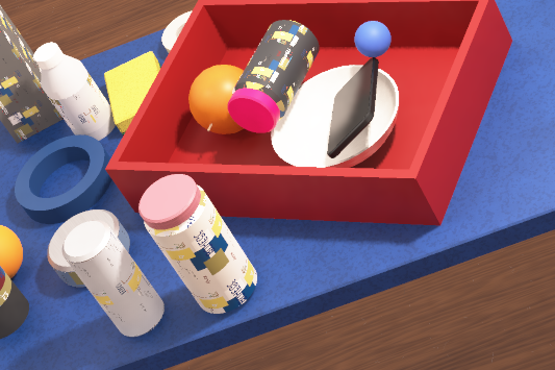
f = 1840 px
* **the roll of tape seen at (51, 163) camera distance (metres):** 2.13
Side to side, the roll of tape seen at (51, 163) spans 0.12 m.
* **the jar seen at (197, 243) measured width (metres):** 0.07
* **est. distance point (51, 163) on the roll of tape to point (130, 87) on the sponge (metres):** 0.14
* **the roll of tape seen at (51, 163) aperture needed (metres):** 0.12
